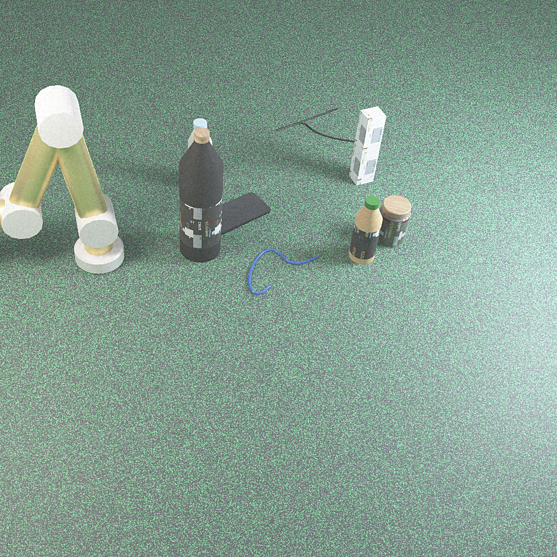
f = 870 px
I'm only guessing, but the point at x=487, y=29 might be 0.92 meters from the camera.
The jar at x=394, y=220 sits 1.88 meters from the camera.
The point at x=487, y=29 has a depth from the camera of 2.62 meters.
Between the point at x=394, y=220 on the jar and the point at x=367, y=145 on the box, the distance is 0.22 meters.
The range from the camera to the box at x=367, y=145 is 1.99 meters.
